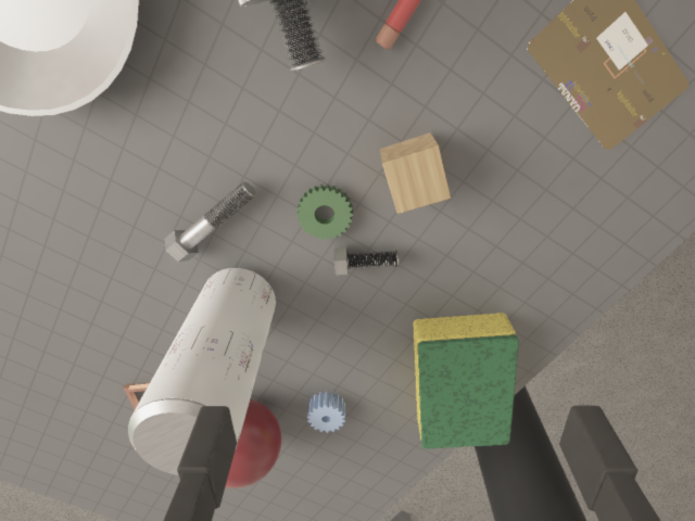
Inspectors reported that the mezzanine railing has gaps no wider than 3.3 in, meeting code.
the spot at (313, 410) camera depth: 14.7 in
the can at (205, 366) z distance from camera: 9.2 in
